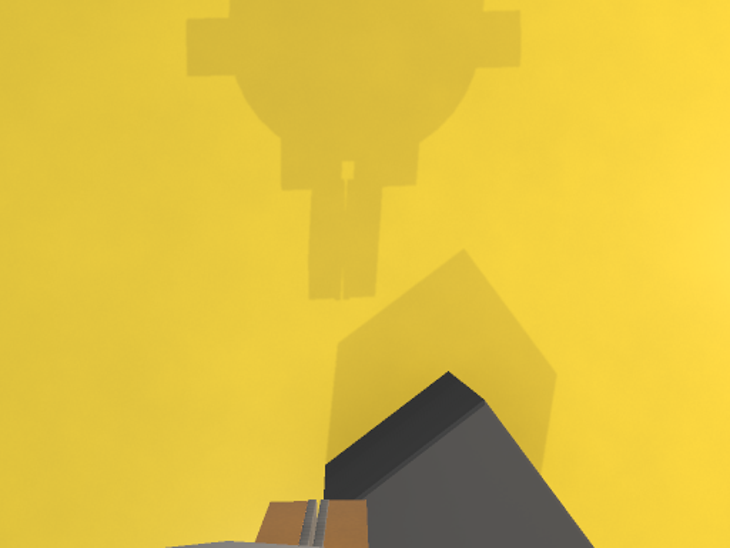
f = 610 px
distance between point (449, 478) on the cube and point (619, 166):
13 cm.
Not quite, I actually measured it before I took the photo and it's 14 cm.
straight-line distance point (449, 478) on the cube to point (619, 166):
14 cm.
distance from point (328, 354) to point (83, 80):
14 cm.
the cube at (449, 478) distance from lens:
17 cm.
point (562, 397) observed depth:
23 cm.
